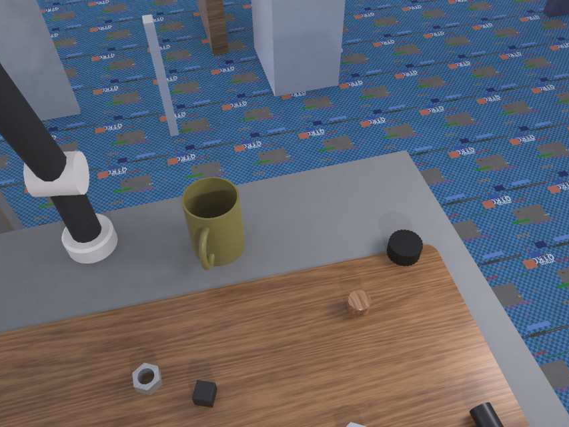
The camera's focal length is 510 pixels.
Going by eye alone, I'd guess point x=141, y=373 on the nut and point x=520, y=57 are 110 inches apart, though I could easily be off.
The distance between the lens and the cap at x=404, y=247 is 29.6 inches.
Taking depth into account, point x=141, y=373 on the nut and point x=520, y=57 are 104.8 inches apart.
